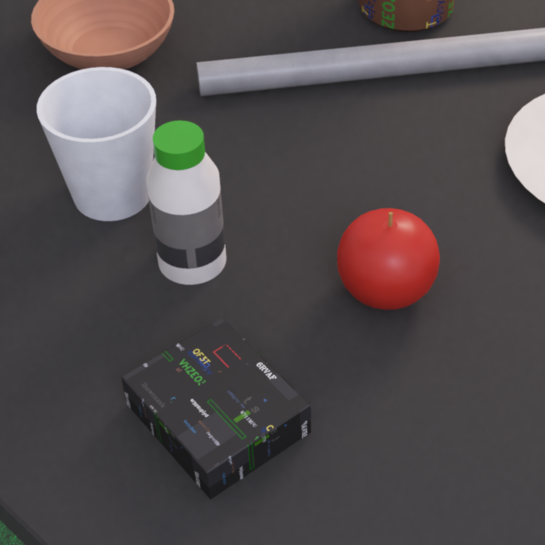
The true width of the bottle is 44 mm.
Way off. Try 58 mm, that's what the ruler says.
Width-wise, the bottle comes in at 58 mm.
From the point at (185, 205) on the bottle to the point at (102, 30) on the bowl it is 386 mm.
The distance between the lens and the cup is 1010 mm.
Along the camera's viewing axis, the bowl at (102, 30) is 1259 mm out.
